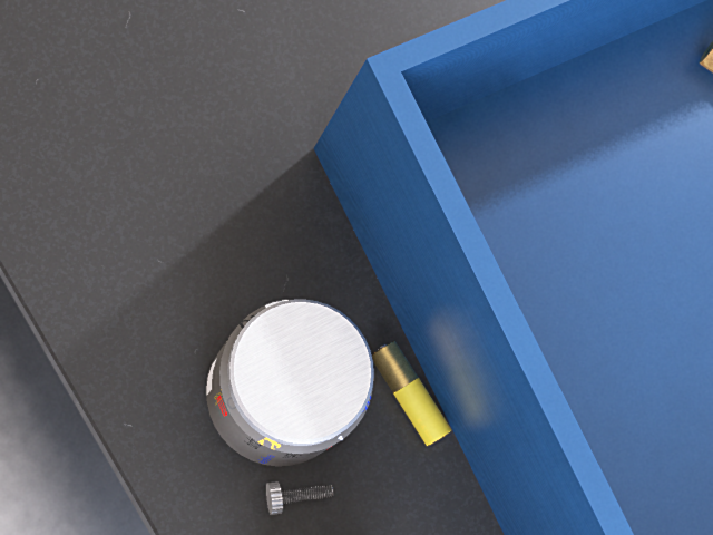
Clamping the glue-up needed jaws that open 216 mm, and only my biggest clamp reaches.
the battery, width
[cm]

It measures about 1.8 cm.

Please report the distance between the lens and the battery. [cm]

Somewhere near 102.8 cm.

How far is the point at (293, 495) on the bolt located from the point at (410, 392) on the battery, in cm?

That's roughly 9.4 cm.

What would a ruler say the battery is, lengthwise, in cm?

6.6 cm or so.

